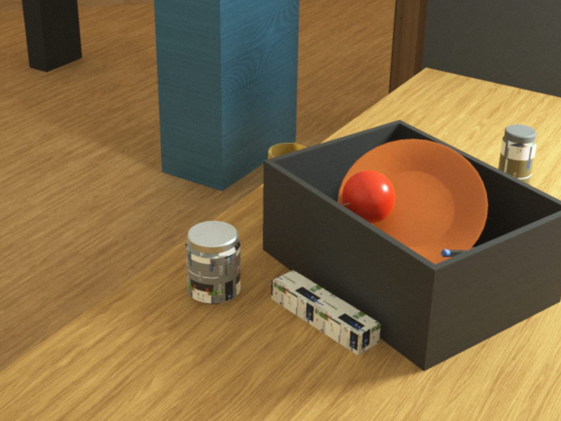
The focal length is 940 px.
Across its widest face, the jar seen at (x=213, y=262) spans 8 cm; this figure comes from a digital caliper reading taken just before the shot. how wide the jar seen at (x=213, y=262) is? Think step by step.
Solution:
Physical size ≈ 8.0 cm, as given
There's nothing to calculate: the width is 8.0 cm.
